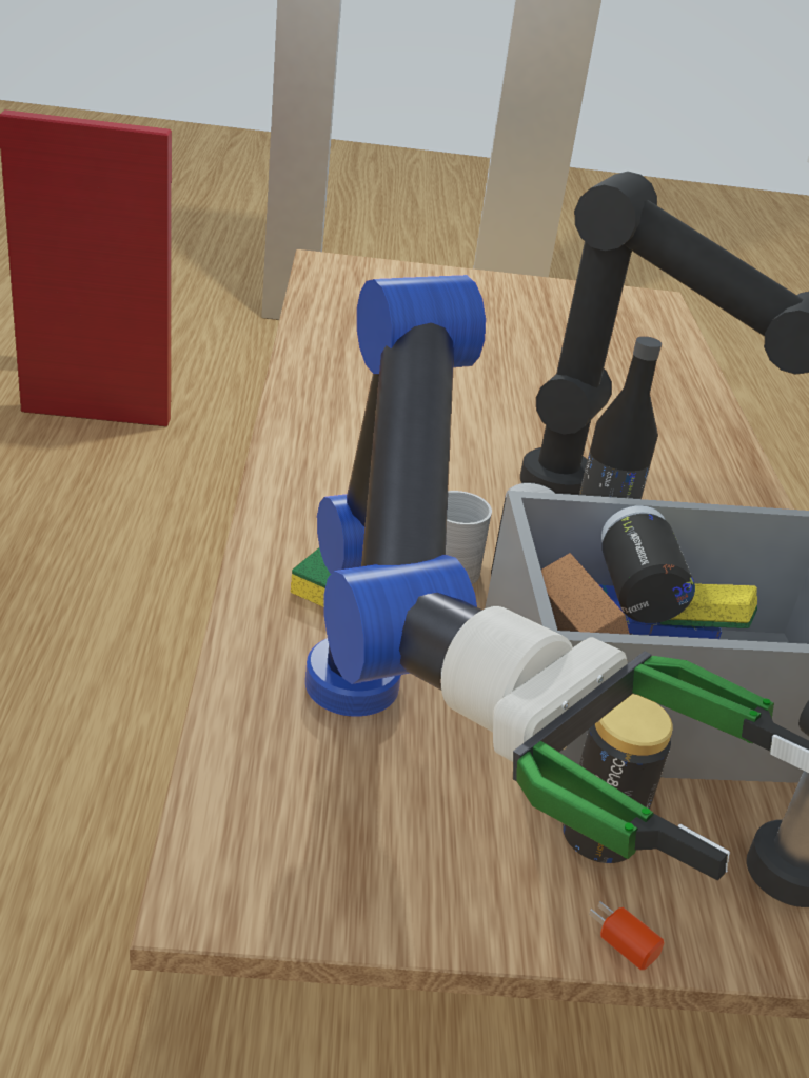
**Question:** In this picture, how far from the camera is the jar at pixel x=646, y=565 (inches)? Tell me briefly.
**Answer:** Around 45.1 inches.

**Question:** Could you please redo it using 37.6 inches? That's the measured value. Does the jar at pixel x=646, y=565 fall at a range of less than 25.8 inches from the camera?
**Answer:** no

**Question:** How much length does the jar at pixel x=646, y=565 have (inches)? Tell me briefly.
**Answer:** 4.2 inches.

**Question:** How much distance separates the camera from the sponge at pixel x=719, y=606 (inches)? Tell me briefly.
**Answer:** Depth: 39 inches.

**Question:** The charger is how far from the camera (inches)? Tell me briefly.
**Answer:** The camera is 31.6 inches from the charger.

